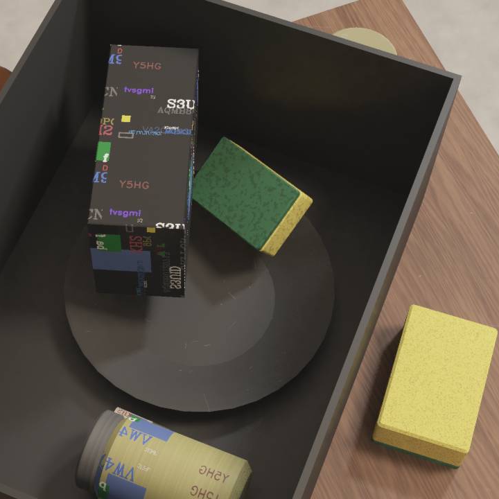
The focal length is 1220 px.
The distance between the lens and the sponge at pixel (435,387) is 90 cm.
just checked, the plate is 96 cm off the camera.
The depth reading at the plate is 96 cm.
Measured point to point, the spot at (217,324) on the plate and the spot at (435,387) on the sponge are 18 cm apart.
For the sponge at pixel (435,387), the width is 7 cm.
